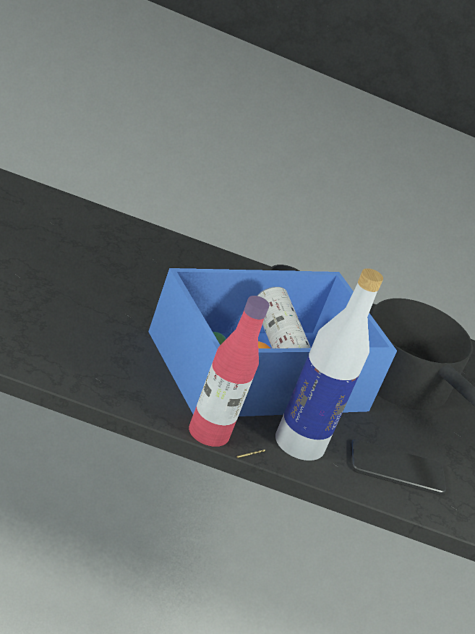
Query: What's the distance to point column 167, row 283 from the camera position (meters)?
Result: 2 m
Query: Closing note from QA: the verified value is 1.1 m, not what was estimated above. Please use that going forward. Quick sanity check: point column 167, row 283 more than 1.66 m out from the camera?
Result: no
